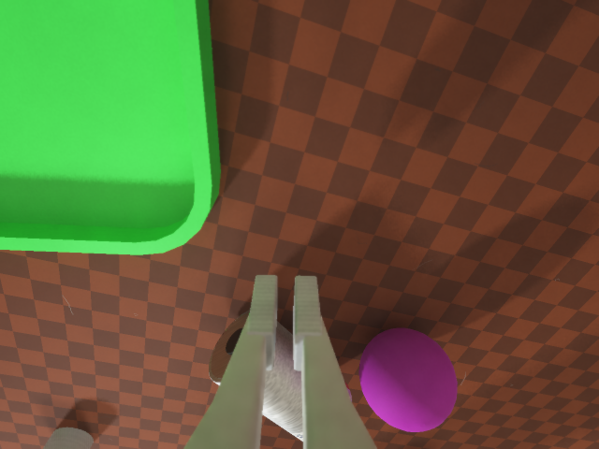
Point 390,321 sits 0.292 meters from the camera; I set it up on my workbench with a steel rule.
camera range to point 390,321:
0.292 meters
